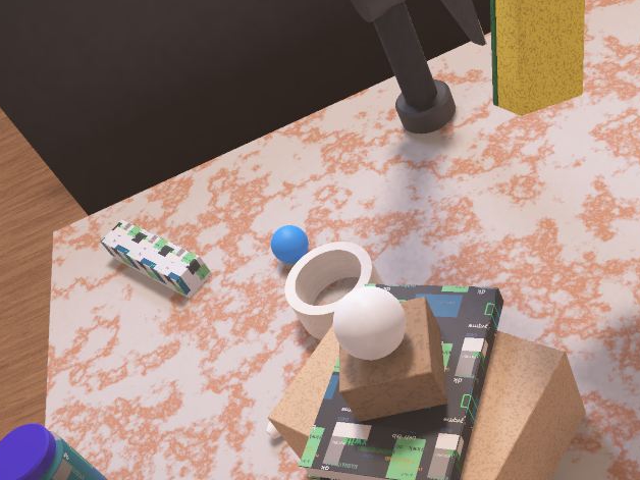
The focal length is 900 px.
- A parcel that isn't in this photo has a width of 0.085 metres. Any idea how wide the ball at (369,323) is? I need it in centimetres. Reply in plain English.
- The span of the ball at (369,323) from edge to edge is 5.4 centimeters.
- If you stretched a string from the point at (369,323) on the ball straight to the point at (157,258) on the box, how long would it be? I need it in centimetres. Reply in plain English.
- Measured point to point, the point at (369,323) on the ball and the point at (157,258) on the box are 49.8 centimeters apart.
